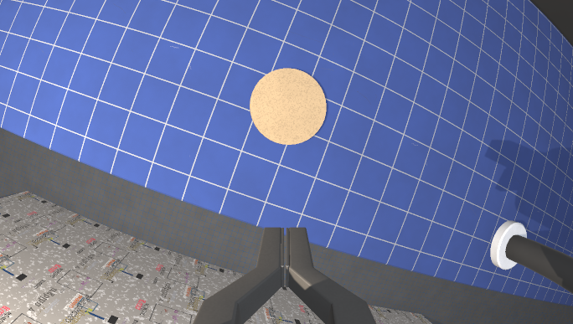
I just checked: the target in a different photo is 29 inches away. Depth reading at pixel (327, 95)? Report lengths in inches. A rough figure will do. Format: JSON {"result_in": 16}
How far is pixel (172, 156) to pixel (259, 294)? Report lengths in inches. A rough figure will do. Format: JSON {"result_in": 12}
